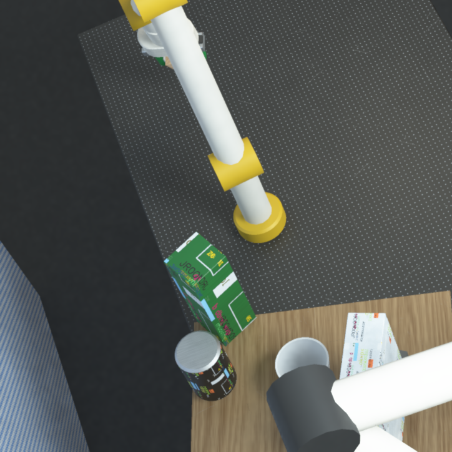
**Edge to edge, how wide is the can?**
Just about 0.07 m.

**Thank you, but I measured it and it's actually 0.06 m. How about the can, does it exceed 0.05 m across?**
Yes

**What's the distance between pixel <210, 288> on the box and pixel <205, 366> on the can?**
It comes to 0.1 m.

